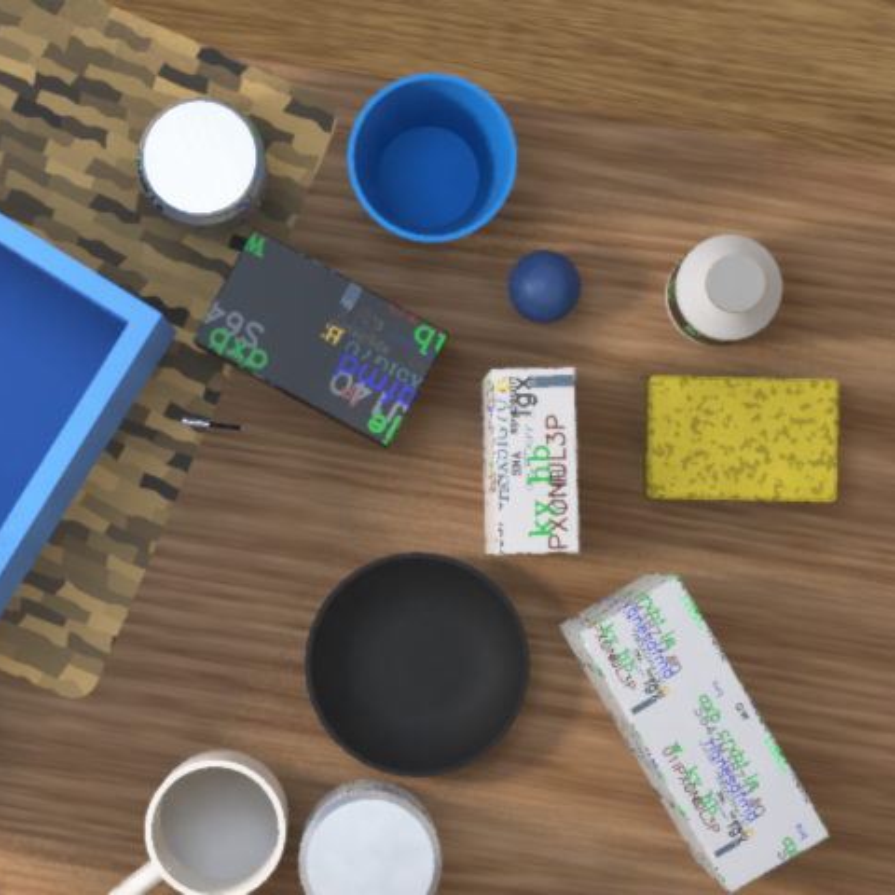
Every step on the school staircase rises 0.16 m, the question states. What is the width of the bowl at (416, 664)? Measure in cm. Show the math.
Depth ≈ 210.9 cm
Opposite edges: (304, 664), (528, 664)
Span in pixels = 528 − 304 = 224 px
Focal length ≈ 3900 px
Actual span = depth × span in pixels ÷ focal length = 210.9 × 224 ÷ 3900 = 12.1 cm
